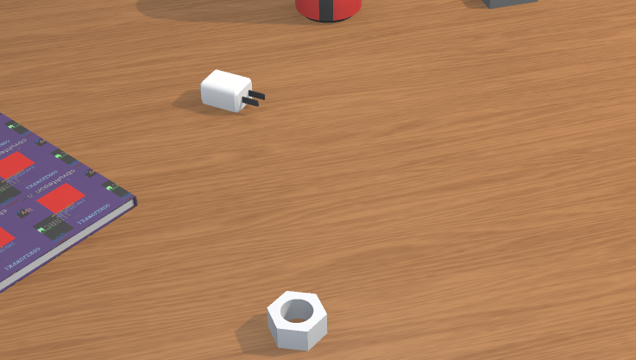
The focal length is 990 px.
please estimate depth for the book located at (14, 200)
843 mm
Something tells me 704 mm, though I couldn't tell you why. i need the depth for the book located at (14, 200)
843 mm
